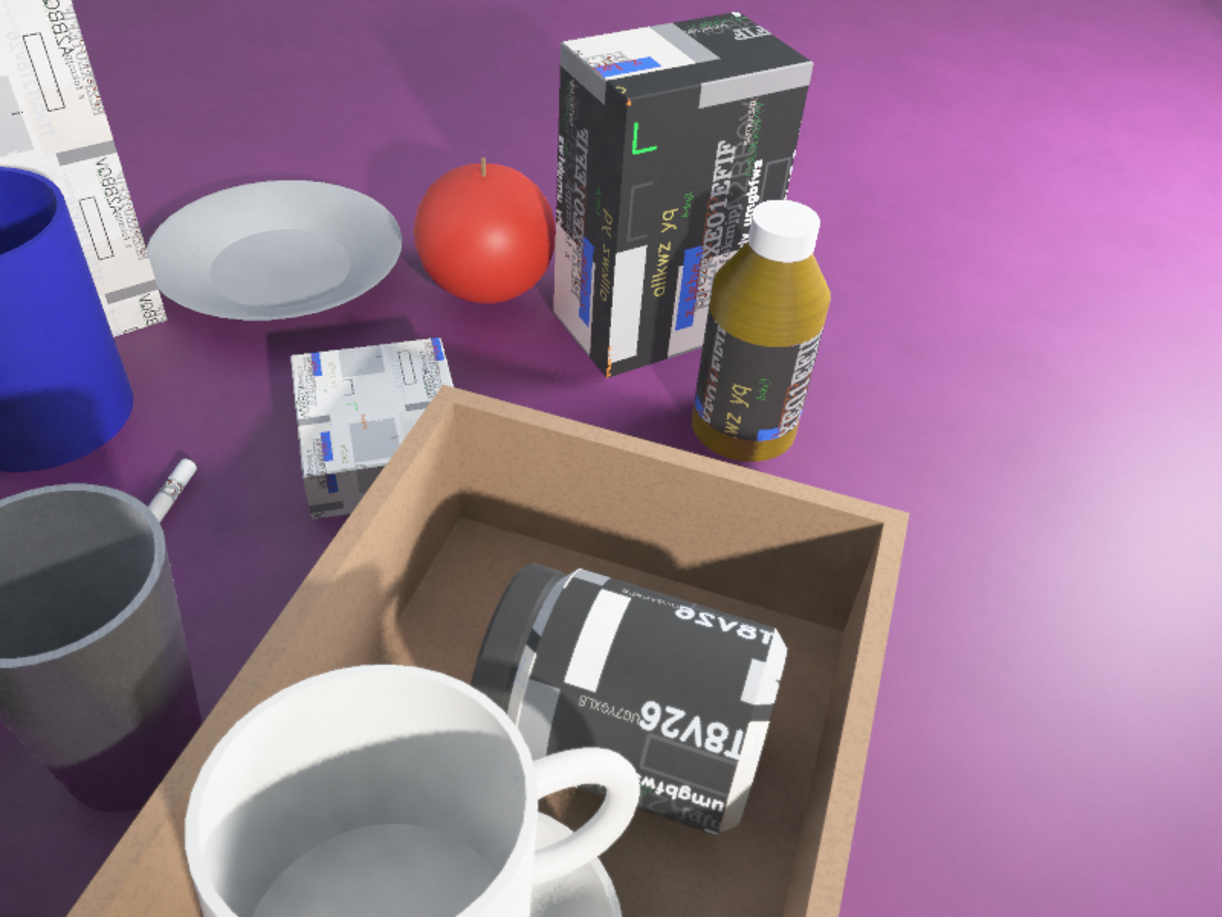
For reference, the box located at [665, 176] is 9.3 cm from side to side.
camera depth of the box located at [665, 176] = 38.4 cm
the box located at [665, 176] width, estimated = 9.3 cm
